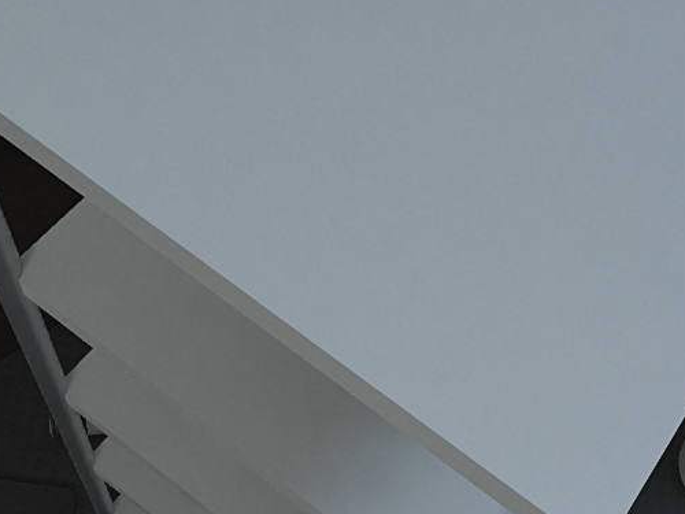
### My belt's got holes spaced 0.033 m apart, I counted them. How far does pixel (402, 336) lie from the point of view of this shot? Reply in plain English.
I'd estimate 0.254 m.

